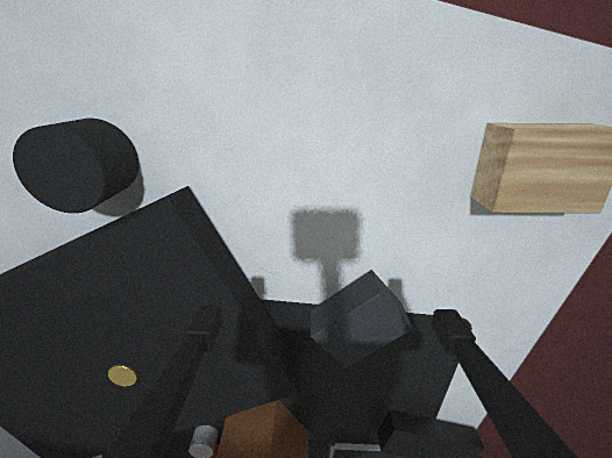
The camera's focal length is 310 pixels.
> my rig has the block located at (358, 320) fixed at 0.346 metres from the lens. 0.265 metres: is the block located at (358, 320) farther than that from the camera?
Yes.
